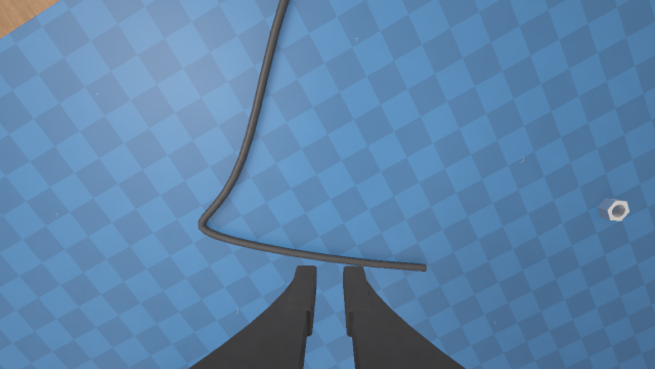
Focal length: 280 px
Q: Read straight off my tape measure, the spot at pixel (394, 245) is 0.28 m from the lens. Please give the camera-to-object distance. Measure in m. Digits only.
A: 0.28
